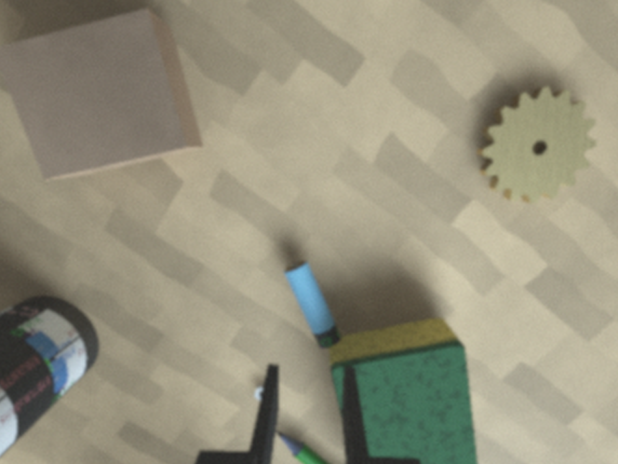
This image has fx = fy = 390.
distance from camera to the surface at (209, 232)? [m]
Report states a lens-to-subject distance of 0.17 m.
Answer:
0.17
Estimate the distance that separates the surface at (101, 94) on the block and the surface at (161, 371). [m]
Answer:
0.123
